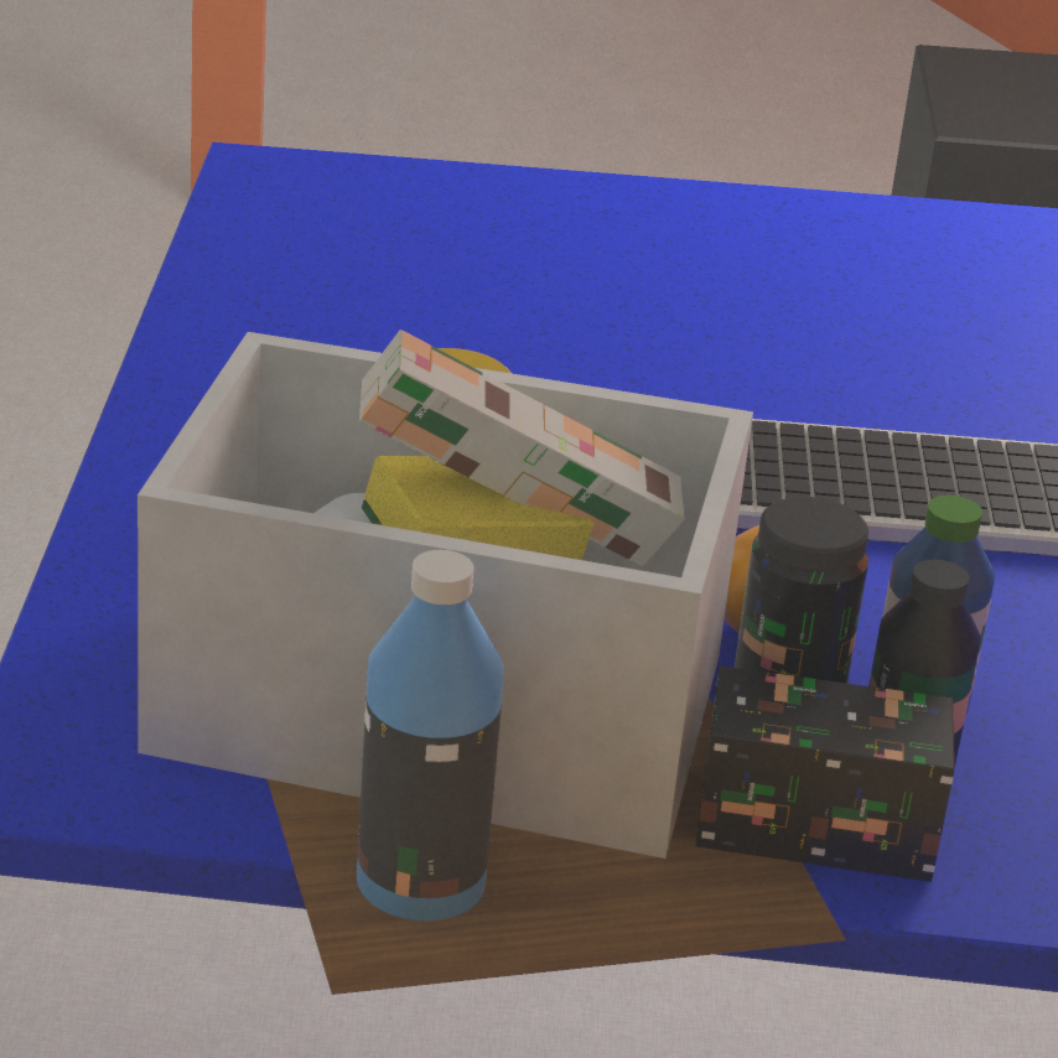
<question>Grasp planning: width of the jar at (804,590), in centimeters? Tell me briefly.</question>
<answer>6 cm, roughly.</answer>
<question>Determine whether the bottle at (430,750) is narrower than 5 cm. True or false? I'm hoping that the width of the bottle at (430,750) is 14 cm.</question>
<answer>false</answer>
